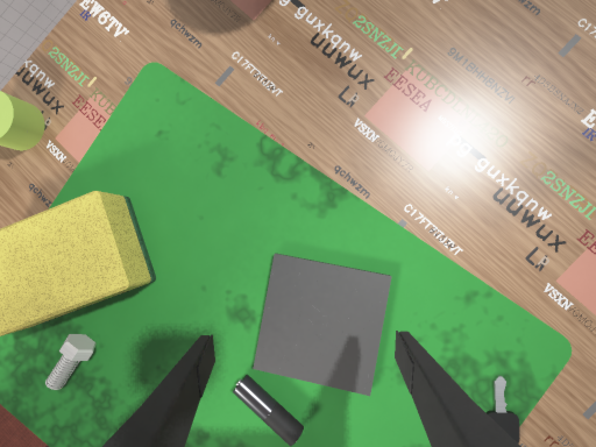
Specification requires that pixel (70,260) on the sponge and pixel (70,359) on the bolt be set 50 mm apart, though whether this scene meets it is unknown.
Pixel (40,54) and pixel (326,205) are 245 mm apart.
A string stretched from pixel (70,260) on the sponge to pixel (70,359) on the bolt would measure 70 mm.
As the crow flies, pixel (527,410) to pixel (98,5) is 406 mm.
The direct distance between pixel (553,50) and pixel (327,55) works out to 144 mm.
